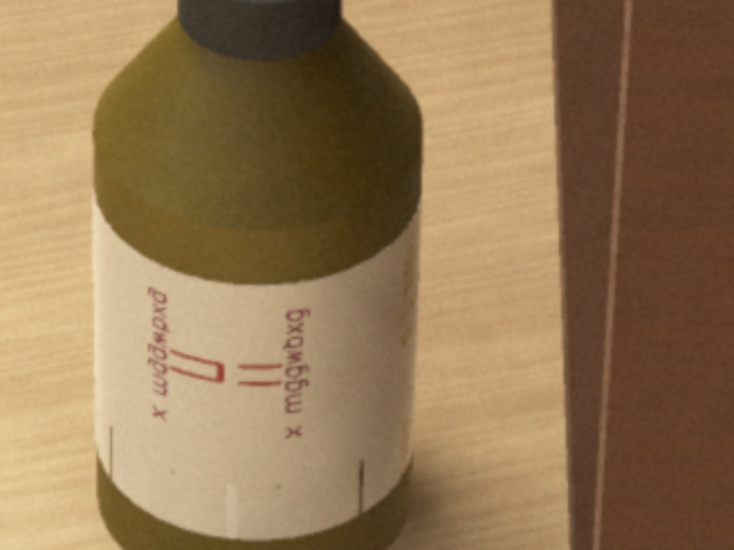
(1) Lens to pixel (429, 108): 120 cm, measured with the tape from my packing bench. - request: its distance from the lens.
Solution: 120 cm.
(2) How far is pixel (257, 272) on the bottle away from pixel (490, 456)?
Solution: 9.8 cm.
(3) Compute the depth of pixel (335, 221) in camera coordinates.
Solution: 103.4 cm.
